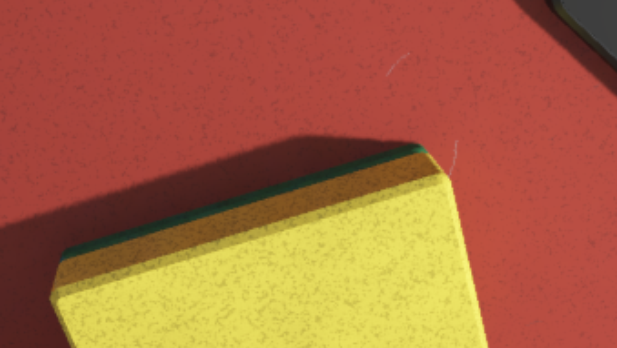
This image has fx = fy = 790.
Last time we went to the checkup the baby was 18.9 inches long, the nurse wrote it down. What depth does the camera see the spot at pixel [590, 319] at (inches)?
Roughly 10.3 inches from the viewpoint.

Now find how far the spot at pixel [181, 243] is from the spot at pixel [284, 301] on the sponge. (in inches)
approx 1.3 inches

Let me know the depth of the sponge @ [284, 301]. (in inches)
That's 8.4 inches.

